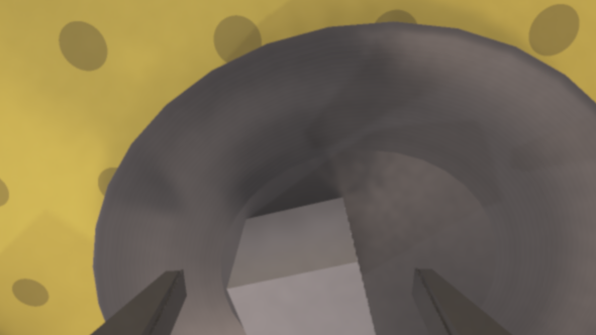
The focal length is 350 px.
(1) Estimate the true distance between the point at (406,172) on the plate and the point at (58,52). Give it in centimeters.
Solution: 13.4 centimetres
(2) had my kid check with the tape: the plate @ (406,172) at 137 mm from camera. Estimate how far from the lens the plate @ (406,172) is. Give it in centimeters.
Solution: 13.7 centimetres
